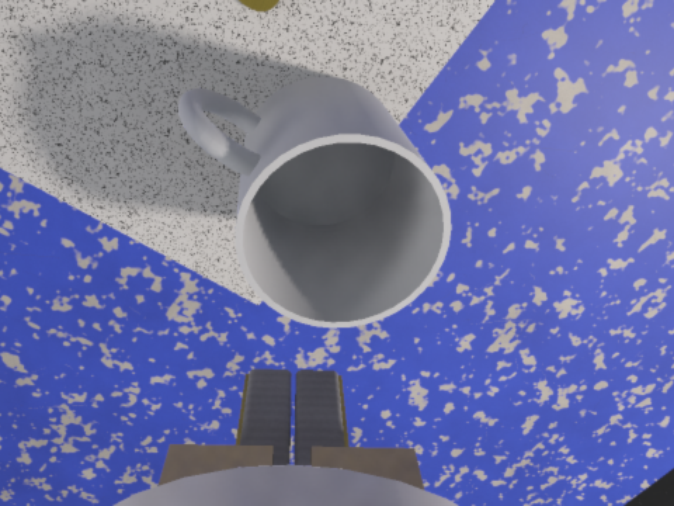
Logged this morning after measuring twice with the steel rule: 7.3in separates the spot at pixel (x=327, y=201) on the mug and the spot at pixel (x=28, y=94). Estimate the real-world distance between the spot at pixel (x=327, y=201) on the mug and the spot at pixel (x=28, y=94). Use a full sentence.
The 3D distance between the spot at pixel (x=327, y=201) on the mug and the spot at pixel (x=28, y=94) comes to 7.3in.
